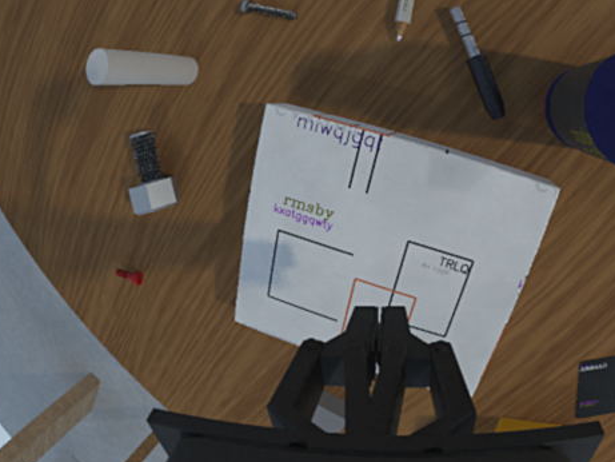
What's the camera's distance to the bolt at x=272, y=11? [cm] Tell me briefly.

21.5 cm or so.

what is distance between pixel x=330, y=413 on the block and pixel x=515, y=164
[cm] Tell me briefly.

That's roughly 20.8 cm.

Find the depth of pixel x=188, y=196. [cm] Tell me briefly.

I'd say 28.1 cm.

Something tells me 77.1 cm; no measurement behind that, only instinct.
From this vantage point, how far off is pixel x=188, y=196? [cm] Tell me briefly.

Around 28.1 cm.

